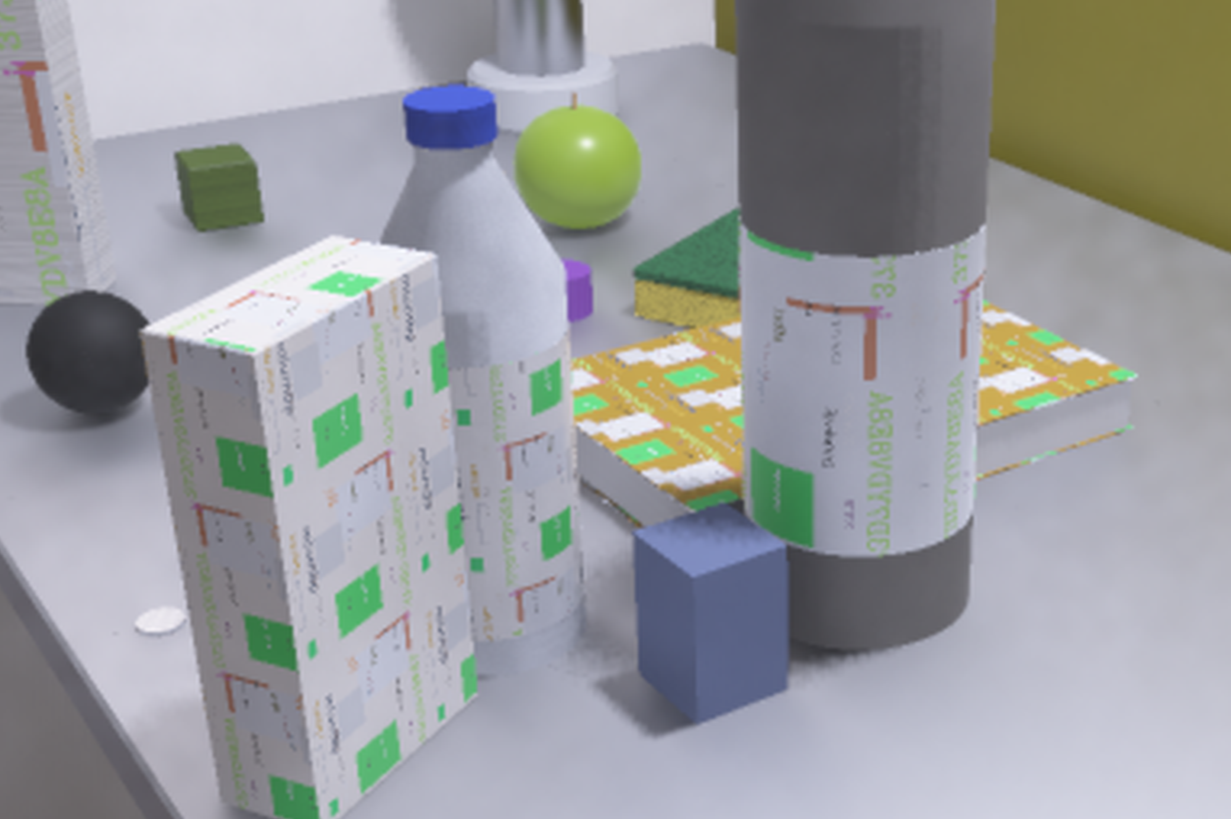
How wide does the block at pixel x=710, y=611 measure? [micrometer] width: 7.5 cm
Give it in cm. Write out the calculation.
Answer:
Actual size = 7.5 cm (from the question)
Answer: 7.5 cm
